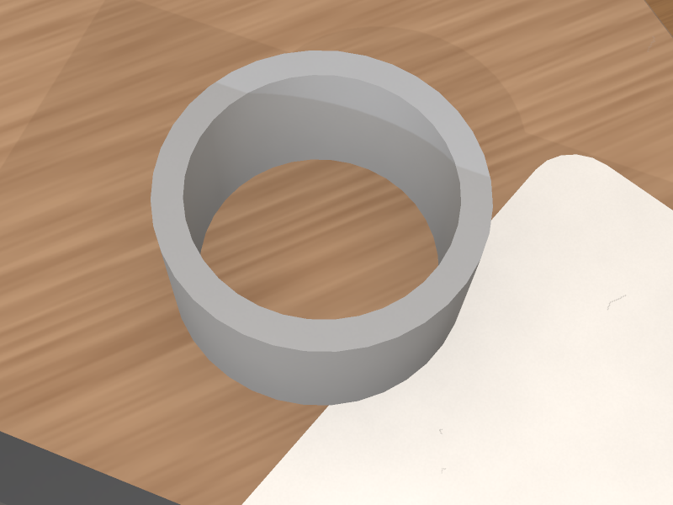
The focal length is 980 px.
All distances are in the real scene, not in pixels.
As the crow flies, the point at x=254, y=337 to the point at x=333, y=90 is 8.4 centimetres.
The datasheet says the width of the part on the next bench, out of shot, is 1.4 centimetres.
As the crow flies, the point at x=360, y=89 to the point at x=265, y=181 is 5.3 centimetres.
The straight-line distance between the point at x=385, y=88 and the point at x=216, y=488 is 12.5 centimetres.
